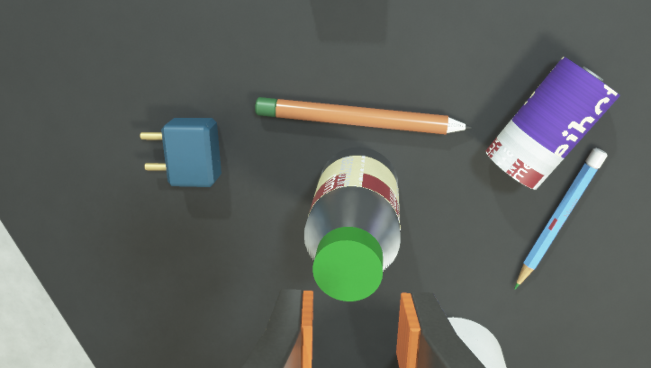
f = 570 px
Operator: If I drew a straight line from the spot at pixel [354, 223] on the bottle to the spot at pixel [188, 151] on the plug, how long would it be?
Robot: 11.6cm.
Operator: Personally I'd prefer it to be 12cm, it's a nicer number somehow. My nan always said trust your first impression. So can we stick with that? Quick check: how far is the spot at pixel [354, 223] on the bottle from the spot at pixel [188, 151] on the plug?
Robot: 11.6cm.
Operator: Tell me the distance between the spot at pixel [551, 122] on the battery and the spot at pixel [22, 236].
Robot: 33.2cm.
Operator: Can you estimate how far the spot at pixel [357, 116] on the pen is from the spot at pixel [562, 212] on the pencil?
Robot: 12.7cm.
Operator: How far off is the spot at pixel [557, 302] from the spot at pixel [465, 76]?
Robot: 15.4cm.
